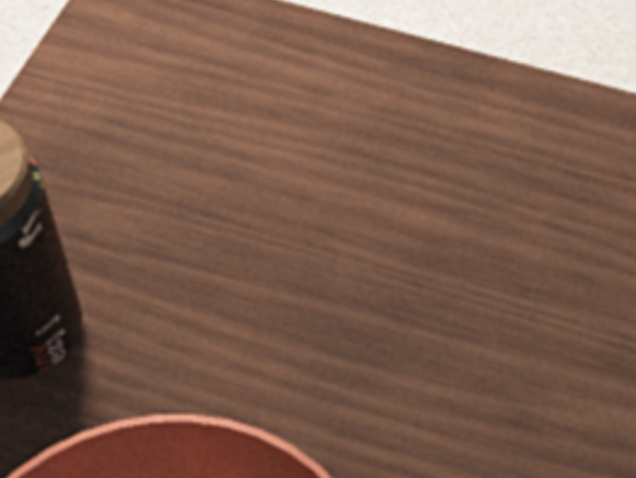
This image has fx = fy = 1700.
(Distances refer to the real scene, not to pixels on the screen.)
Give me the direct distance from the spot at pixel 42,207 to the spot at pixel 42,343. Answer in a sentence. The distance from the spot at pixel 42,207 to the spot at pixel 42,343 is 0.076 meters.
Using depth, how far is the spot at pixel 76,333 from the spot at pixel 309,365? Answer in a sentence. From the spot at pixel 76,333 to the spot at pixel 309,365 it is 0.108 meters.
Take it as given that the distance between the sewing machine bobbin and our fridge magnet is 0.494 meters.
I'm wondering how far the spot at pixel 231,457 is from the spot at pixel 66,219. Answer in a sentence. Measured point to point, the spot at pixel 66,219 and the spot at pixel 231,457 are 0.188 meters apart.
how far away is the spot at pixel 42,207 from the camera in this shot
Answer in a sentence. Measured from the camera, the spot at pixel 42,207 is 0.724 meters away.
